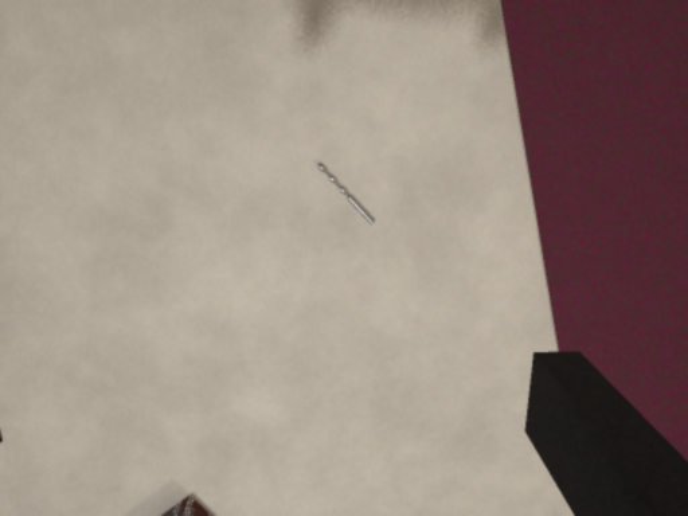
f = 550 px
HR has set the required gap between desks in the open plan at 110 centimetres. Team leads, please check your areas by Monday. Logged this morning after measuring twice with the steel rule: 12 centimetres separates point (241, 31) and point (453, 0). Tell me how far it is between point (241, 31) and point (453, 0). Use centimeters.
12 centimetres
